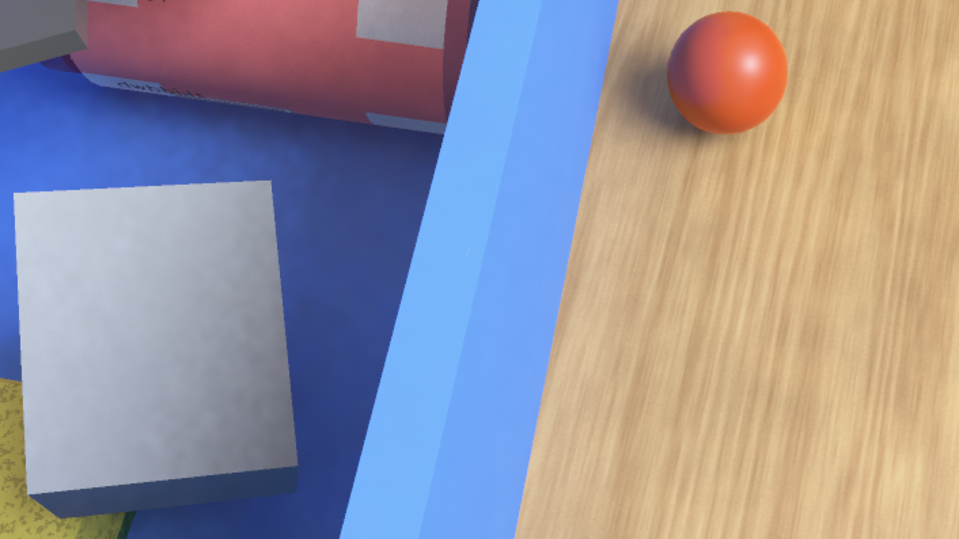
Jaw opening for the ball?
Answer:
The physical width of the ball comes out to 41 mm.
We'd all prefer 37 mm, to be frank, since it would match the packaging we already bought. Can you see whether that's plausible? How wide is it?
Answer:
In reality, the ball is 41 mm wide.
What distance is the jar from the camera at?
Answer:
Seen from the camera, the jar lies at a depth of 390 mm.
